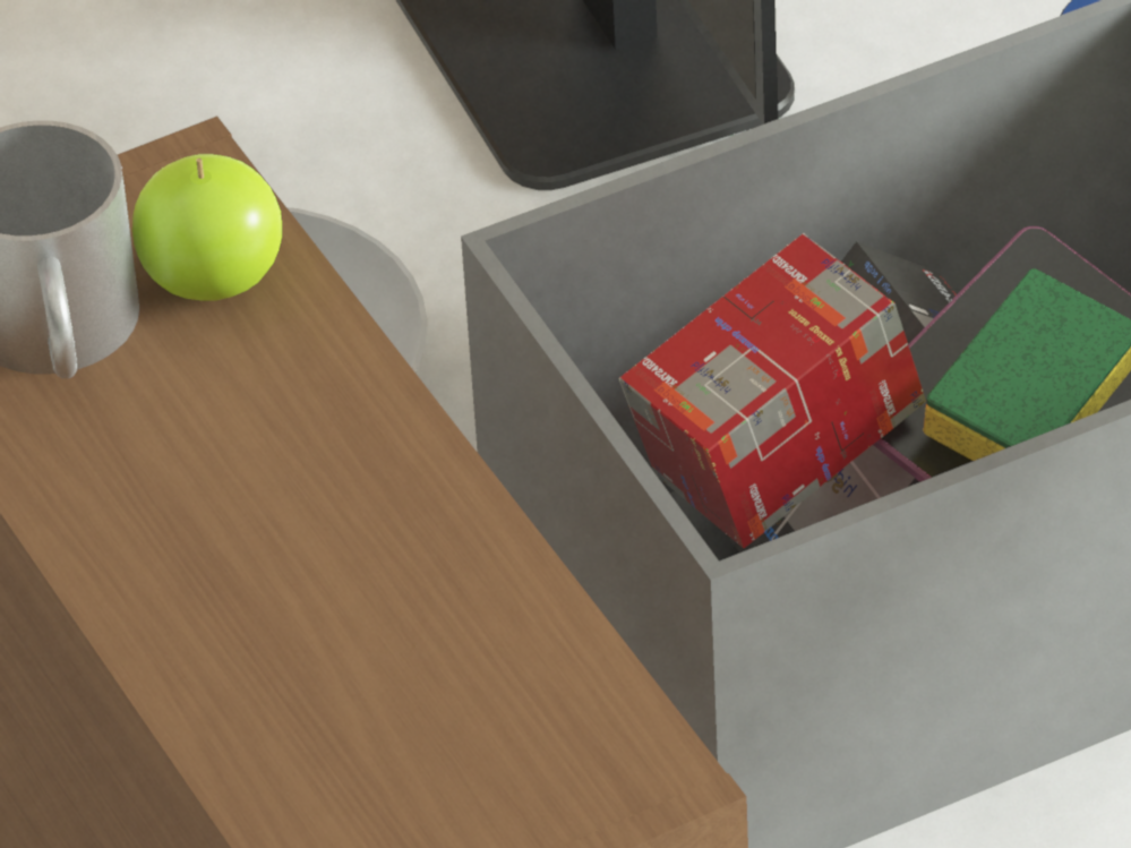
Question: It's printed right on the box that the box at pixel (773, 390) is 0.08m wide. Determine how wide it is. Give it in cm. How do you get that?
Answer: Actual span = 8.0 cm (from the question)
So the width is 8.0 cm.
